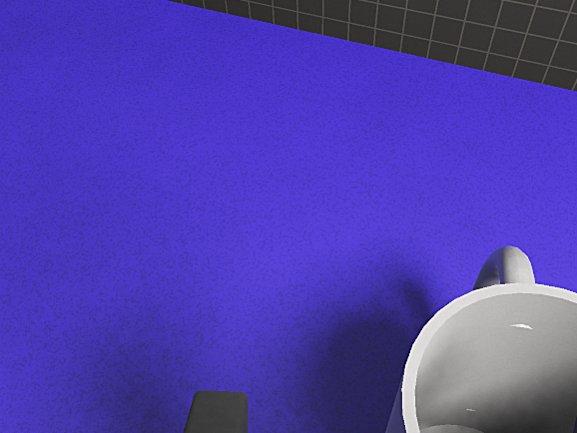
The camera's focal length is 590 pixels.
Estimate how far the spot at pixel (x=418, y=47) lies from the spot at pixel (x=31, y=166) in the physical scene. ~499 millimetres
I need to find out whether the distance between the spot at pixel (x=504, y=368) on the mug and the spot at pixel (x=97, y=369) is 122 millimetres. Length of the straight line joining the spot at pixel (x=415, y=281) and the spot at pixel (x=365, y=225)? ~40 millimetres
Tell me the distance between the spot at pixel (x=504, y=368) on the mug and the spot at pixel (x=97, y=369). ~172 millimetres
